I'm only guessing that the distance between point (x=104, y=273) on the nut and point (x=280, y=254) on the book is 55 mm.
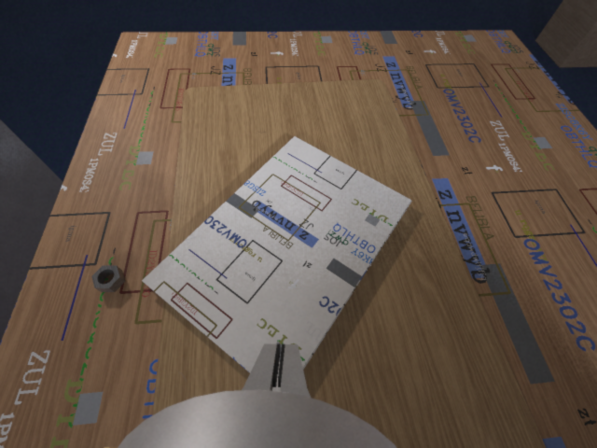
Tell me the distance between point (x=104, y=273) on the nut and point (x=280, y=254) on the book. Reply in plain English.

The 3D distance between point (x=104, y=273) on the nut and point (x=280, y=254) on the book comes to 145 mm.

